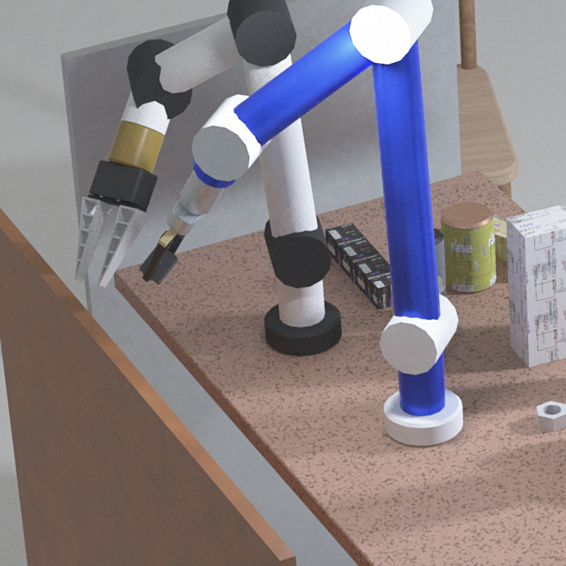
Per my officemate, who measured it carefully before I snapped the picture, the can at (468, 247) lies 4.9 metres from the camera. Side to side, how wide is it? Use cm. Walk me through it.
Depth = 490.0 cm (your figure)
Edge pixels: (444, 248), (494, 246)
Apparent size = √((494 - 444)² + (248 - 246)²) = 50 px
Focal length ≈ 3500 px
Actual size = depth × apparent size / focal length = 490.0 × 50 / 3500 = 7.0 cm
